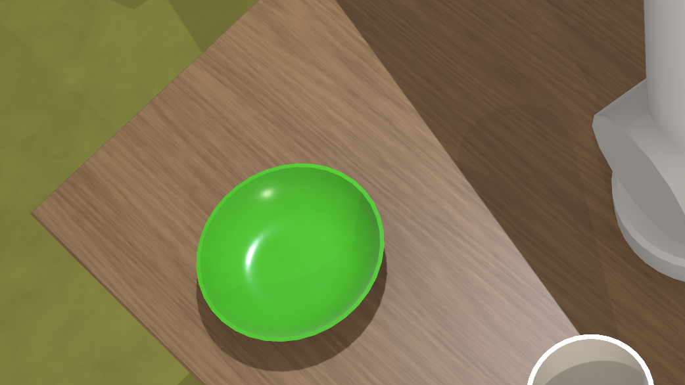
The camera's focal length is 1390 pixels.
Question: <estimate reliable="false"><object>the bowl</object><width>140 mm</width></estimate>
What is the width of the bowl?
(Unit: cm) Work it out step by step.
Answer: Depth ≈ 99.4 cm
Opposite edges: (221, 320), (358, 184)
Apparent size = √((358 - 221)² + (320 - 184)²) = 193 px
Real size = depth × apparent size / focal length = 99.4 × 193 / 1390 = 13.8 cm
